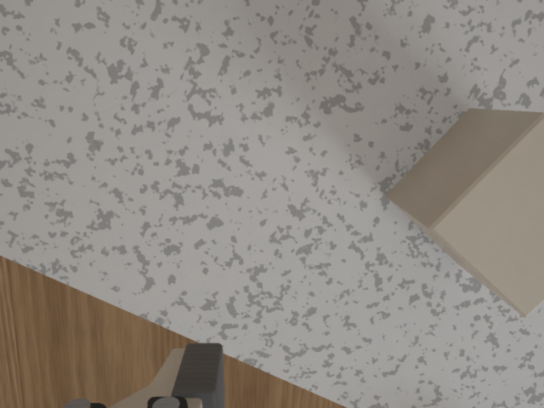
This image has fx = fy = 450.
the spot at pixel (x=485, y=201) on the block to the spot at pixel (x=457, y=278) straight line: 0.081 meters
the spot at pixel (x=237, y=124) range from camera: 0.206 meters
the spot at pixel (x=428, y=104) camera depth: 0.208 meters
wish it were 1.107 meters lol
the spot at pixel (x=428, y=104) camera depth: 0.208 meters
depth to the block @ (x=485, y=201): 0.162 meters
